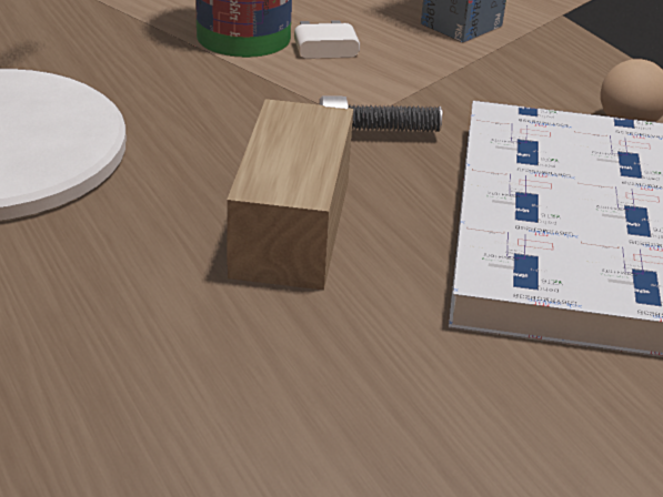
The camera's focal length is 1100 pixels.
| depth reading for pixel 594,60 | 76 cm. |
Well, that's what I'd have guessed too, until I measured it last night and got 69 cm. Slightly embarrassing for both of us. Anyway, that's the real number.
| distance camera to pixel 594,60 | 69 cm. |
